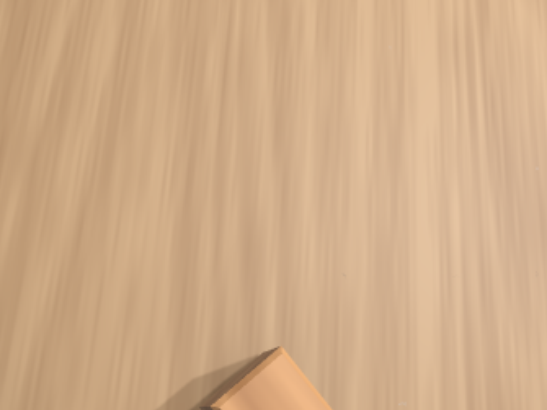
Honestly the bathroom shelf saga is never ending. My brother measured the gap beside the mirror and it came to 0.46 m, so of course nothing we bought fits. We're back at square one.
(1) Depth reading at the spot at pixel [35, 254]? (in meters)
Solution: 0.17 m.
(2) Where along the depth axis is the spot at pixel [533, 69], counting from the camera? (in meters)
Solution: 0.22 m.
